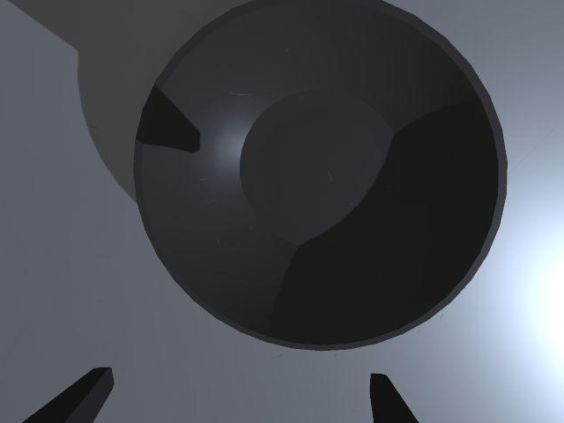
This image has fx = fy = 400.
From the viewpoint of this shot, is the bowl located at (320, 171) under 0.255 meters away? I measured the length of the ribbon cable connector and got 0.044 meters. Yes
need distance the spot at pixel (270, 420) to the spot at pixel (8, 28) 0.242 meters
